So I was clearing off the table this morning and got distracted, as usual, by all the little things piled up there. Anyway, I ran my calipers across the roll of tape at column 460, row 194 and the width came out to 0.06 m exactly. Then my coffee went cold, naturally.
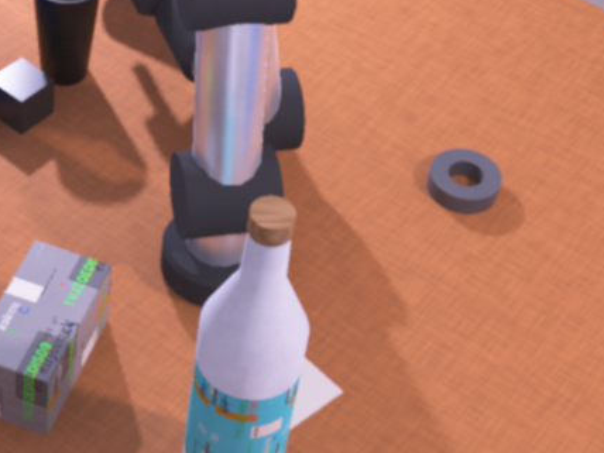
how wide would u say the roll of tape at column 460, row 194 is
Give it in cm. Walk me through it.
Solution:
Actual size ≈ 6.0 cm (given)
Answer: 6.0 cm
